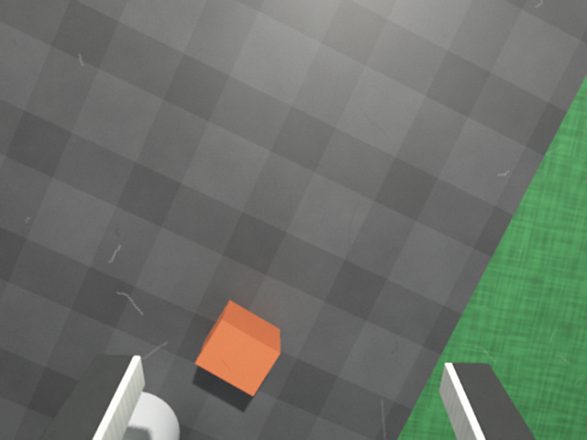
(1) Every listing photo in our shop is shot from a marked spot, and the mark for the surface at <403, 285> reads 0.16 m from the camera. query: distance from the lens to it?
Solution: 0.16 m.
